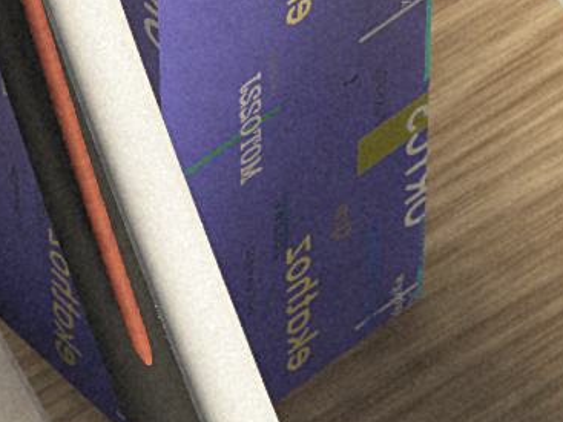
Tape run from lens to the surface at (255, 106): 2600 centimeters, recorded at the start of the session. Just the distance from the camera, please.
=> I think there's been a mix-up: it looks like 103 centimeters, not 2600 centimeters.
